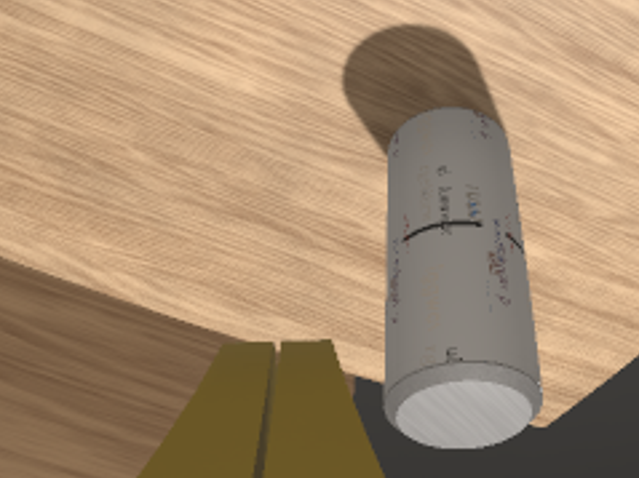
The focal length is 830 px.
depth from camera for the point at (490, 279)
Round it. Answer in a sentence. The point at (490, 279) has a depth from the camera of 27 centimetres.
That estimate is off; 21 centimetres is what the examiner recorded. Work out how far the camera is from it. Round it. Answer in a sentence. Relative to the camera, the point at (490, 279) sits at a depth of 21 centimetres.
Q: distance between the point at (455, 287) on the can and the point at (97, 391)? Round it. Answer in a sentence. In the real scene, the point at (455, 287) on the can and the point at (97, 391) are separated by 45 centimetres, point to point.
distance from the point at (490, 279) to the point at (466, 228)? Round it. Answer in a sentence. The vector from the point at (490, 279) to the point at (466, 228) has a length of 2 centimetres.
